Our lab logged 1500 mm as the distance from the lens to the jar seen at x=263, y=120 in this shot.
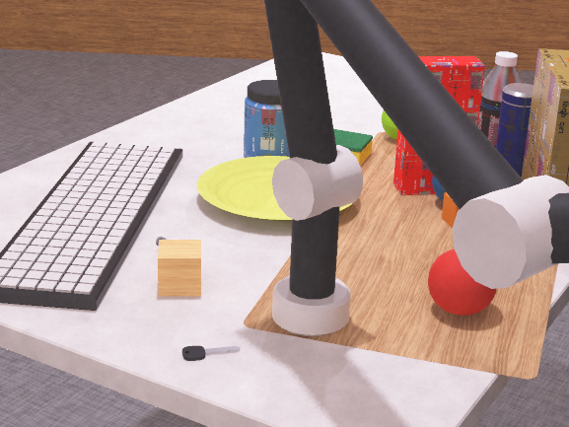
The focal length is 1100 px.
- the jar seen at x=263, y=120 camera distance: 1500 mm
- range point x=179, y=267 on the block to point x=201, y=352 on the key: 126 mm
